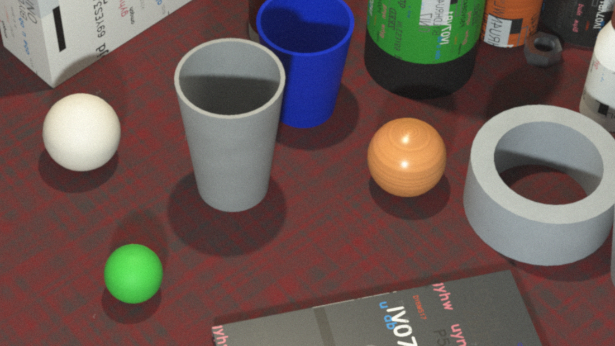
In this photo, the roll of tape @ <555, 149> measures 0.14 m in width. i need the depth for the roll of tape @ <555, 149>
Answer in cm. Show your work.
Real size = 14.0 cm (your figure)
Edge pixels: (468, 164), (614, 204)
Apparent size = sqrt((614 - 468)**2 + (204 - 164)**2) = 151 px
Focal length ~ 1330 px
Distance = focal length * real size / apparent size = 1330 * 14.0 / 151 = 123.3 cm
